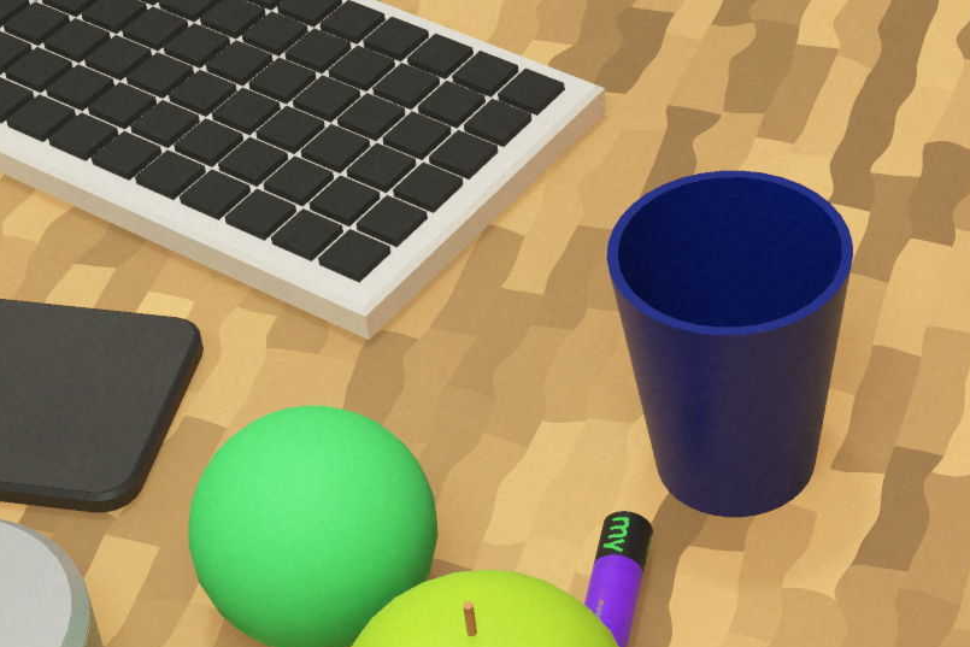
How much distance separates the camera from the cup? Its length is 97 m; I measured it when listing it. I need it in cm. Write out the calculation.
97 m can't be right, so I'll go by the picture.
Actual span ≈ 9.7 cm
Edge pixels: (710, 173), (790, 501)
Span in the image = √((790 − 710)² + (501 − 173)²) = 338 px
Focal length ≈ 2590 px
Distance from the camera = focal length × actual span ÷ span in the image = 2590 × 9.7 ÷ 338 = 74.3 cm
